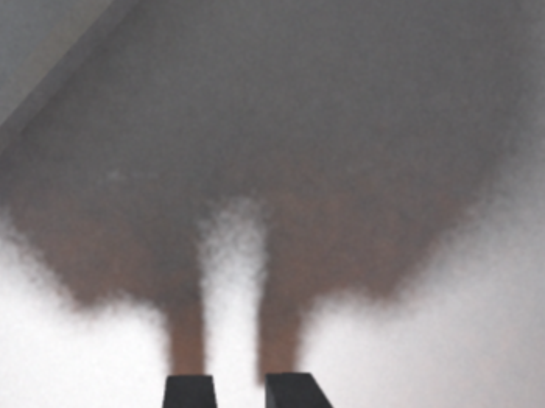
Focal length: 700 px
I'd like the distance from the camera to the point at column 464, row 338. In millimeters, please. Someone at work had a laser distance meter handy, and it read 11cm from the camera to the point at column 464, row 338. 110
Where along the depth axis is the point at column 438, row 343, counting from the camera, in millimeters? 109
